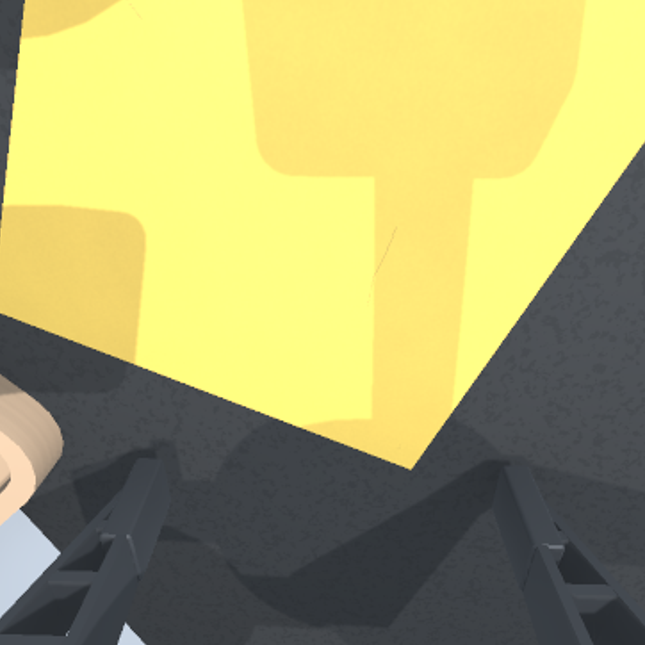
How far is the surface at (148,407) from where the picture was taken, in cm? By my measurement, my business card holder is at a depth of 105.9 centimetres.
That's 13.4 centimetres.
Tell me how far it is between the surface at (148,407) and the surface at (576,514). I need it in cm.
Approximately 12.1 centimetres.
